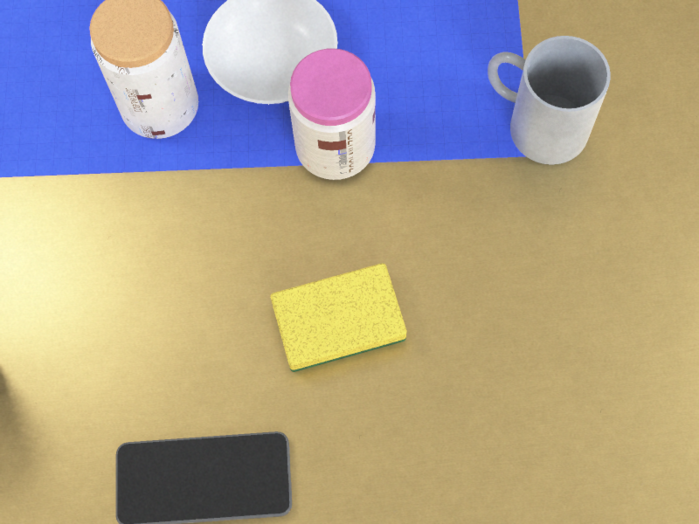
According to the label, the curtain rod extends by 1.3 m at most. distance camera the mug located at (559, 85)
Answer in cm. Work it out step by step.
Real span: about 9.5 cm
Edge pixels: (513, 113), (608, 85)
Span in pixels = sqrt((608 - 513)^2 + (113 - 85)^2) = 99 px
Focal length: about 1150 px
Depth = focal length * real span / span in pixels = 1150 * 9.5 / 99 = 110.4 cm
